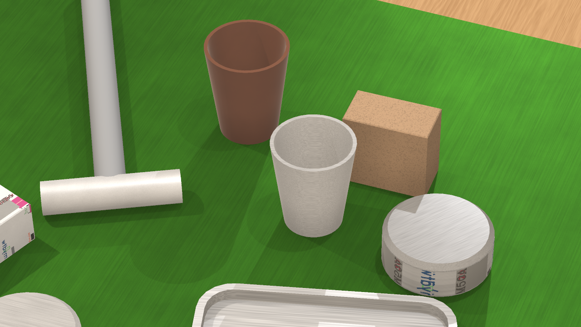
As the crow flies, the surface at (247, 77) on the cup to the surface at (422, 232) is 0.19 metres.
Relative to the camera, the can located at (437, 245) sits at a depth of 1.46 metres.
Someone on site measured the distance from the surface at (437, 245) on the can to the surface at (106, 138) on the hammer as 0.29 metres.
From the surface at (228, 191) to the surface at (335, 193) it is 0.11 metres.
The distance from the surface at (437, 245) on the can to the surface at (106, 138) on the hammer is 0.29 metres.
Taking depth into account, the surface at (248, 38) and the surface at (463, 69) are 0.2 metres apart.
